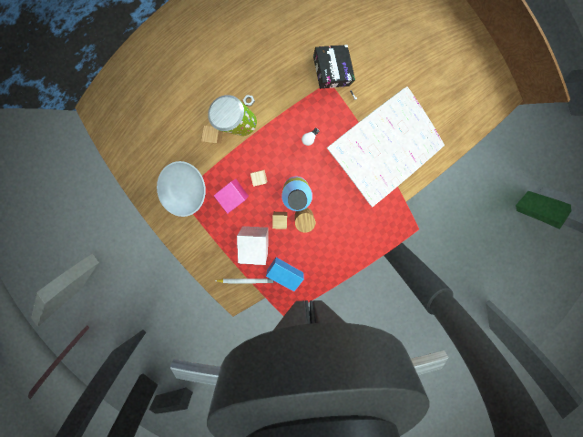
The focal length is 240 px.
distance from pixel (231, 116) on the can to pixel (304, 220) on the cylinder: 22.4 cm
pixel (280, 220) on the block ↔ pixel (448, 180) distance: 123 cm
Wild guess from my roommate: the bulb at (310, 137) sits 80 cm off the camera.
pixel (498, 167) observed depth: 114.5 cm
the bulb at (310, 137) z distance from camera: 40.9 cm
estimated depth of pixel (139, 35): 34.8 cm
